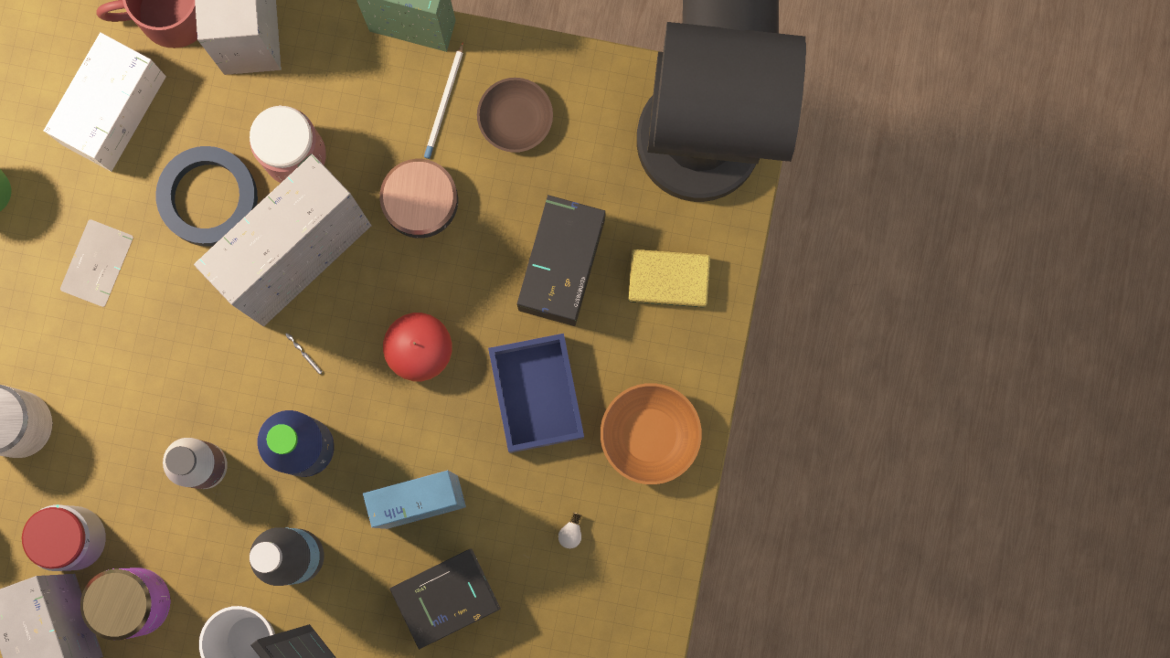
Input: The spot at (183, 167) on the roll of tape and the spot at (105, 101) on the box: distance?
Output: 0.11 m
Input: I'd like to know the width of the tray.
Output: 0.08 m
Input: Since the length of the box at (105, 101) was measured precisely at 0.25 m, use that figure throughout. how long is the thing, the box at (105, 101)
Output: 0.25 m
